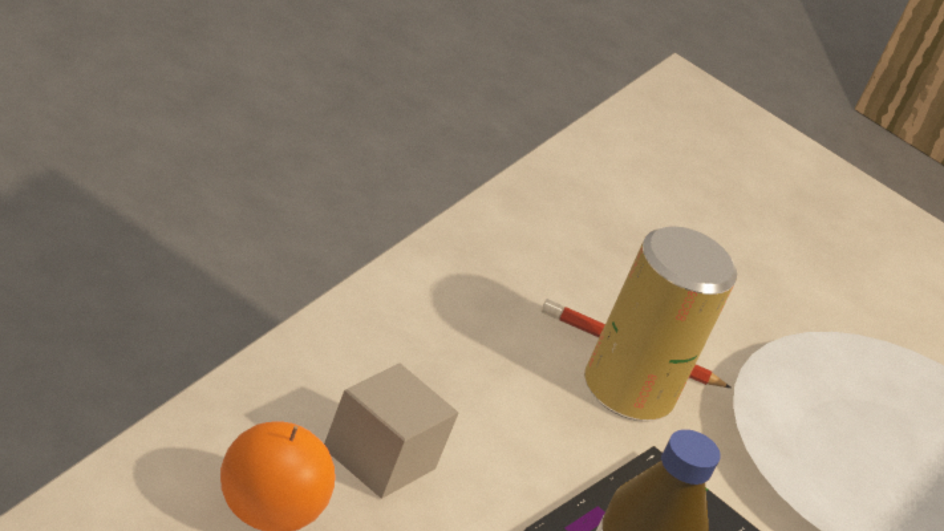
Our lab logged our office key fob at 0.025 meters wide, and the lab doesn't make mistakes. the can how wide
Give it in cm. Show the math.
Depth ≈ 154.4 cm
Opposite edges: (616, 303), (704, 345)
Span in the image = √((704 − 616)² + (345 − 303)²) = 98 px
Focal length ≈ 2350 px
Actual span = depth × span in the image ÷ focal length = 154.4 × 98 ÷ 2350 = 6.4 cm
